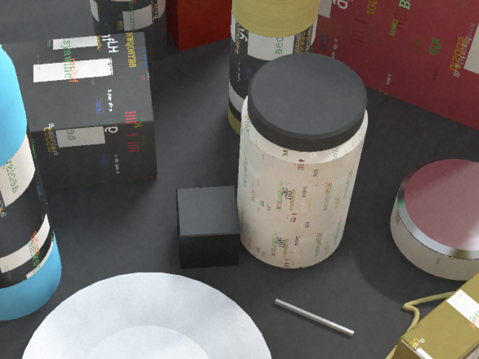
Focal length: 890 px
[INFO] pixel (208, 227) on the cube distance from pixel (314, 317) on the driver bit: 93 mm
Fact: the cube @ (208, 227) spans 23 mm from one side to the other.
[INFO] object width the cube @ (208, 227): 23 mm
